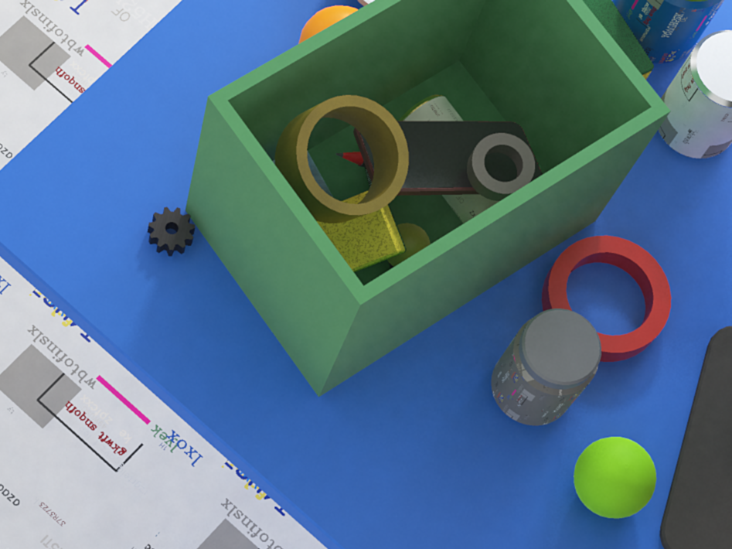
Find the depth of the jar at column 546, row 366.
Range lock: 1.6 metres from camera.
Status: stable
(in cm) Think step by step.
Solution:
Distance from the camera = 160.0 cm (given)
So the depth is 160.0 cm.
